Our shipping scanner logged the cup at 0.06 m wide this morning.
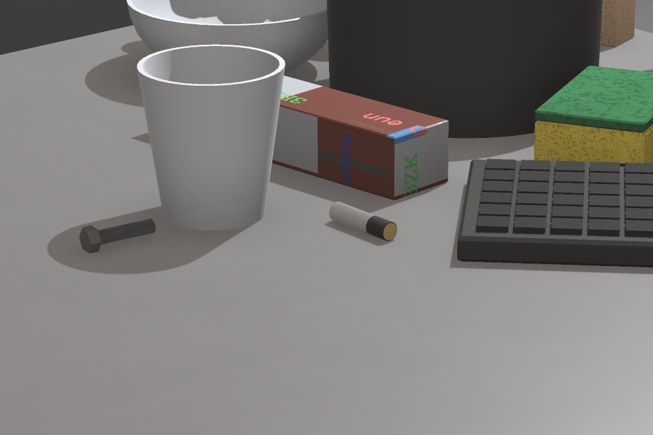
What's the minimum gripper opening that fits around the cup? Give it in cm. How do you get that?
Physical size ≈ 6.0 cm, as given
Answer: 6.0 cm
